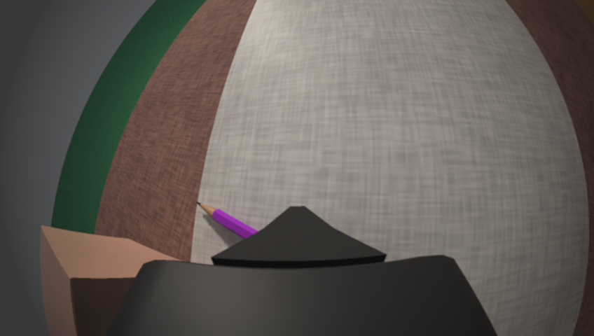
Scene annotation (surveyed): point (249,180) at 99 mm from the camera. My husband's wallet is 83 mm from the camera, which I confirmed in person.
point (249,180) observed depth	99 mm.
